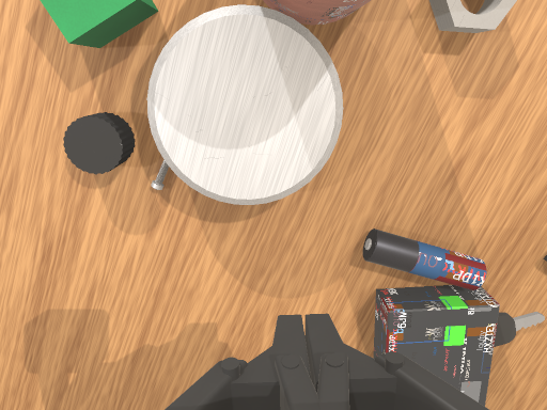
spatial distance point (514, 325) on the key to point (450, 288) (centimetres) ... 5.2
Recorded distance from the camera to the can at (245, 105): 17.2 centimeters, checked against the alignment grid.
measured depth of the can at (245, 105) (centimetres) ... 17.2
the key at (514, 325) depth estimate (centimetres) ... 24.8
